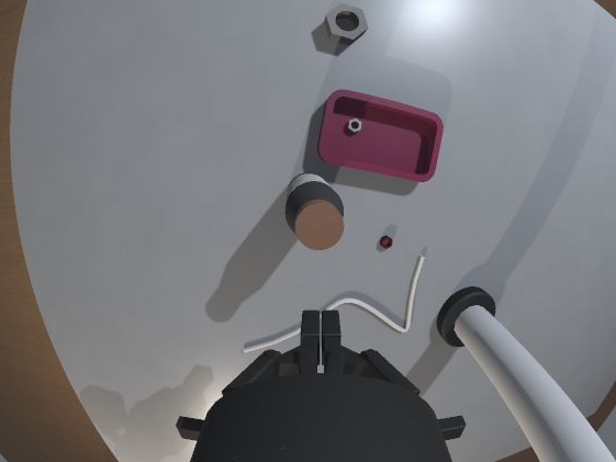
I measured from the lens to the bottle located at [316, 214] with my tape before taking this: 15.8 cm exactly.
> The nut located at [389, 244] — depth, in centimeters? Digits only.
29
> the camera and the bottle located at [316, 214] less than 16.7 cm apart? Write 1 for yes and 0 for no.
1
